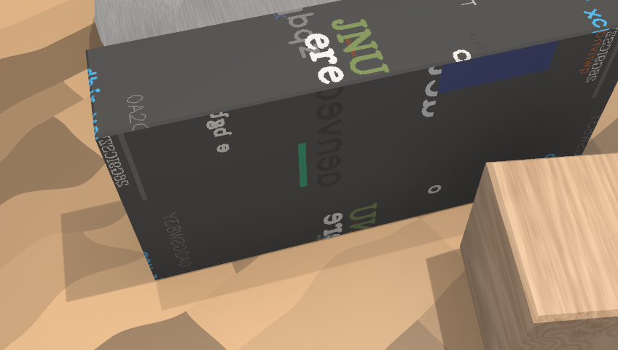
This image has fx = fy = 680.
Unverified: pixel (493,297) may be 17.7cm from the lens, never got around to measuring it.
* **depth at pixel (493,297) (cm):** 22.7
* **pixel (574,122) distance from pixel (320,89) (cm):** 10.8
